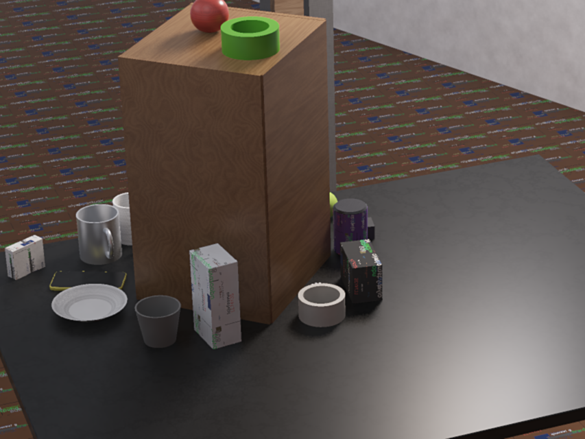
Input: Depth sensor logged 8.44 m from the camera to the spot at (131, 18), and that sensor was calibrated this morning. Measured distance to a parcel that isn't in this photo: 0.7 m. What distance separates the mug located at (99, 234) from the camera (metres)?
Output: That's 4.41 m.
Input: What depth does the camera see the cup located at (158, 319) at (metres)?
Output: 4.02 m.
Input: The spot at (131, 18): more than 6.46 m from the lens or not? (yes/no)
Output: yes
